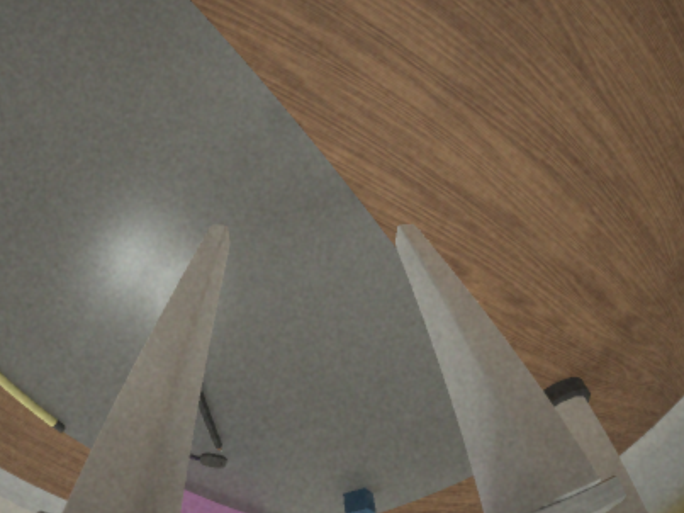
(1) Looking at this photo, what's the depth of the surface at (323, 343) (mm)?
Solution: 247
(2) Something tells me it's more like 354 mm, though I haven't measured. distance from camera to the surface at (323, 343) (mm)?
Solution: 247
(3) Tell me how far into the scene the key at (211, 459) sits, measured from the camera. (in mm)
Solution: 317
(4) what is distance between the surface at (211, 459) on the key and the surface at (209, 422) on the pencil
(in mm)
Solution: 79
